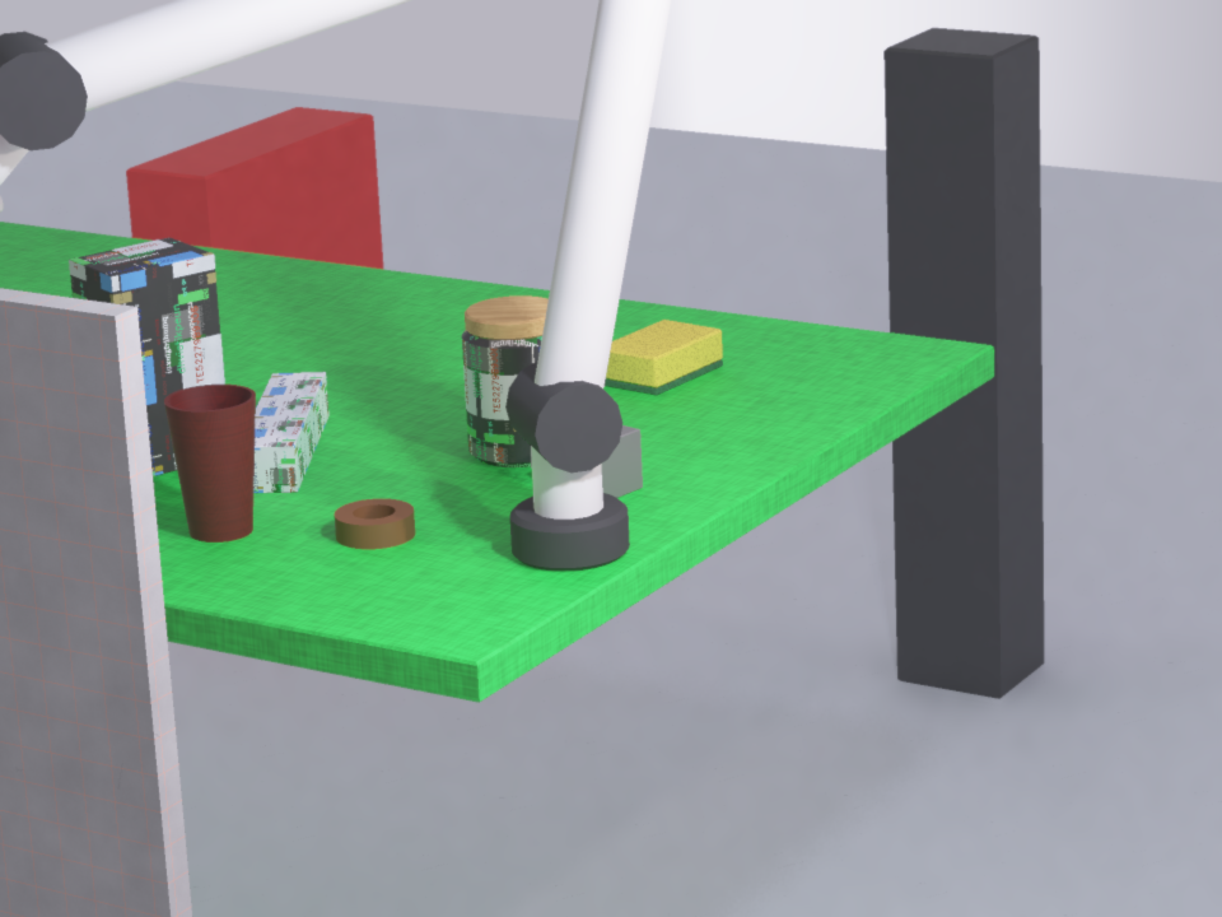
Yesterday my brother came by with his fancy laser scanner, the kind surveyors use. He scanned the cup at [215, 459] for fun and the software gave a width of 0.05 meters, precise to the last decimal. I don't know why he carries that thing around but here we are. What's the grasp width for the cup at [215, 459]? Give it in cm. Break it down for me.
Actual span ≈ 5.0 cm (your figure)
No estimate is needed, so the answer is 5.0 cm.
